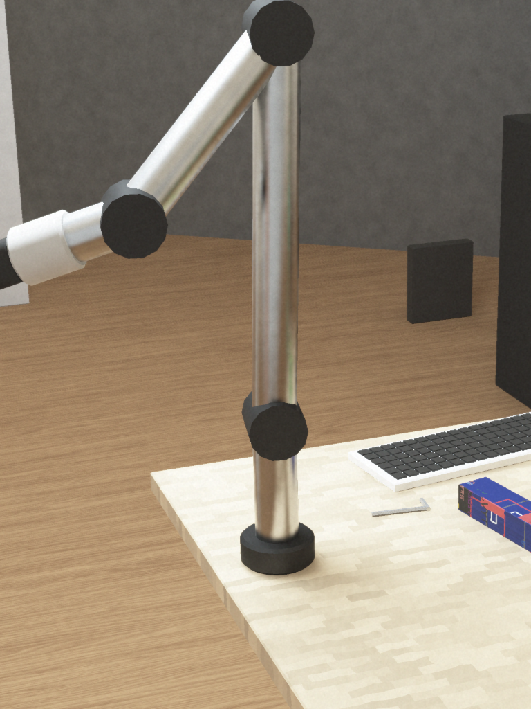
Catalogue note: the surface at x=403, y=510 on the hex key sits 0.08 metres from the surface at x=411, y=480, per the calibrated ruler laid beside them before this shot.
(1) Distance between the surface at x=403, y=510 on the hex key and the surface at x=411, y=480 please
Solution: Between the surface at x=403, y=510 on the hex key and the surface at x=411, y=480, the distance is 0.08 metres.
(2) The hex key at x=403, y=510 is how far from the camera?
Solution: Measured from the camera, the hex key at x=403, y=510 is 1.84 metres away.
